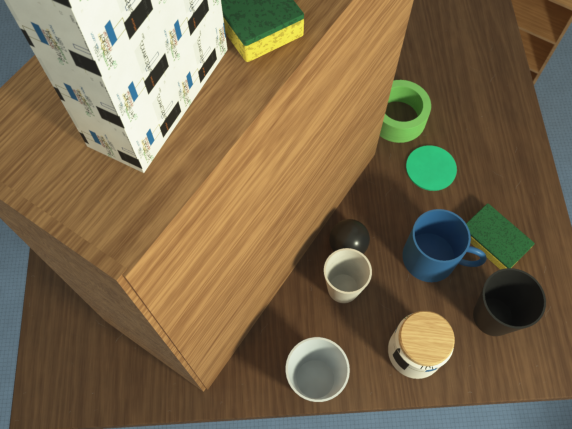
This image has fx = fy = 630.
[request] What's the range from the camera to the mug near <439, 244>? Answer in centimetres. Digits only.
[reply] 107
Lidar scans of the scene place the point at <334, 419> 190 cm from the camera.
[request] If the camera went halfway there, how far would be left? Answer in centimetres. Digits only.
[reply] 95
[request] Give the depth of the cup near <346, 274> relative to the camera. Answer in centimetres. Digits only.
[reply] 107
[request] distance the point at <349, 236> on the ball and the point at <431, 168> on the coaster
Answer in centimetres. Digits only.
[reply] 24
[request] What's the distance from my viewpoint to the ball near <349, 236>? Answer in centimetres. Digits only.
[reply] 103
